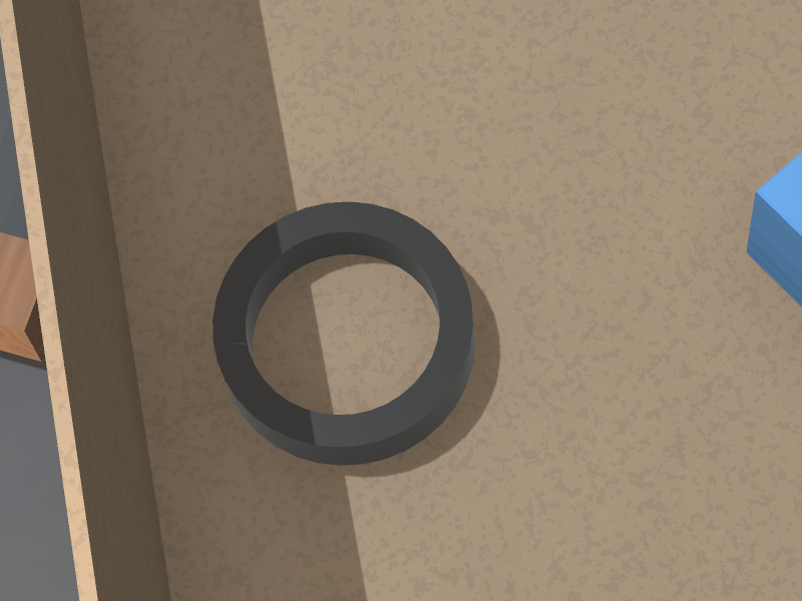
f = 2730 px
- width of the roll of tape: 10 centimeters
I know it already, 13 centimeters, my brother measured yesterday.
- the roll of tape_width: 13 centimeters
